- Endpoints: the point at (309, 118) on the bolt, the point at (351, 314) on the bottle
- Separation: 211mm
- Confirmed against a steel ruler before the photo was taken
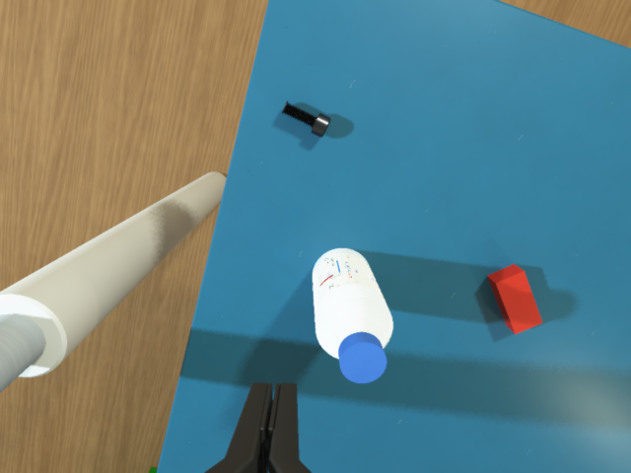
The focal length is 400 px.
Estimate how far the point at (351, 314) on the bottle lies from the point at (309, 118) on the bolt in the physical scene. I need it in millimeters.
Straight line: 211mm.

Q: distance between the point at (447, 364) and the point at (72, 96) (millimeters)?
I get 1554mm.

